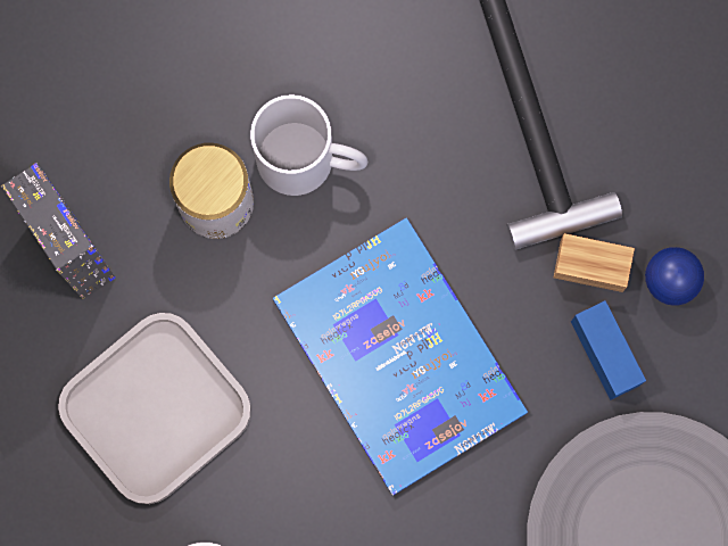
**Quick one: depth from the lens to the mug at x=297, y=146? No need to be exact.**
206 cm

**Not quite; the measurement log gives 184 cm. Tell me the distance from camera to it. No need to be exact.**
184 cm

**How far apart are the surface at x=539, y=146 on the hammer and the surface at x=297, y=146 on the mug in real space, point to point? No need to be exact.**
21 cm

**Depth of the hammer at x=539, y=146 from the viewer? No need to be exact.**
182 cm

